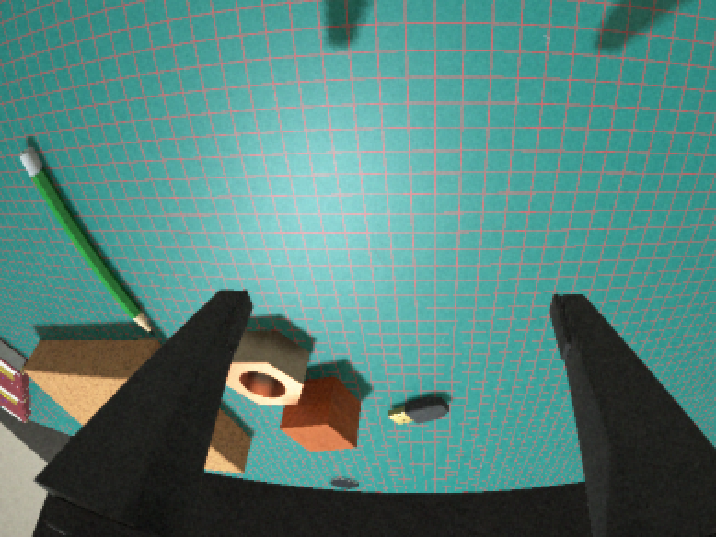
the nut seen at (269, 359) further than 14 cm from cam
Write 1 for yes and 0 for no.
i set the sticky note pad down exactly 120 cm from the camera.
1

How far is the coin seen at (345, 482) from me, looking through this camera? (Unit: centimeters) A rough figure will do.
36

